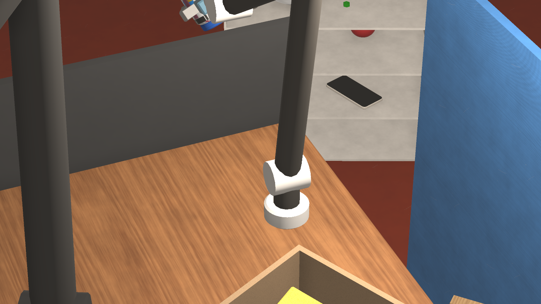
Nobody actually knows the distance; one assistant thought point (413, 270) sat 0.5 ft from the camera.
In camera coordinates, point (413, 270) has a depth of 10.1 ft.
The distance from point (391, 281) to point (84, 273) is 1.7 ft.
